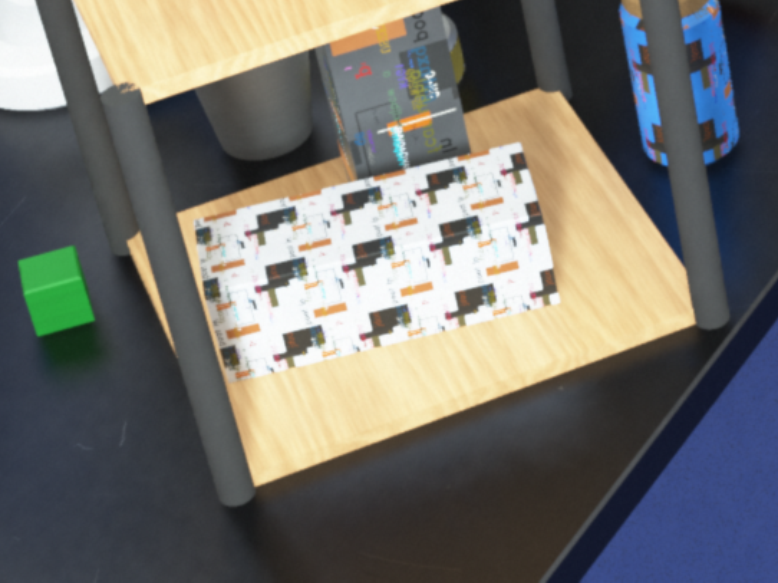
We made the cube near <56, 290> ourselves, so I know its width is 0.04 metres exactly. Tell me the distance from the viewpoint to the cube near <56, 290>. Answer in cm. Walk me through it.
Physical size = 4.0 cm (your figure)
Opposite edges: (26, 299), (85, 282)
Size in the image = sqrt((85 - 26)^2 + (299 - 282)^2) = 61 px
Focal length: about 3090 px
Depth = focal length * physical size / size in the image = 3090 * 4.0 / 61 = 202.6 cm
